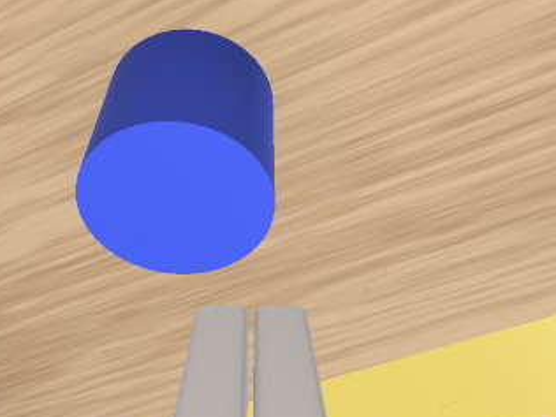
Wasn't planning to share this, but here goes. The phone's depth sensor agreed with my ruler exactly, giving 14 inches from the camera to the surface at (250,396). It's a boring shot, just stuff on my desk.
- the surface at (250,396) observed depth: 14 inches.
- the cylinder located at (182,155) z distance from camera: 7.4 inches.
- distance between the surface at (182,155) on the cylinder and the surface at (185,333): 6.1 inches.
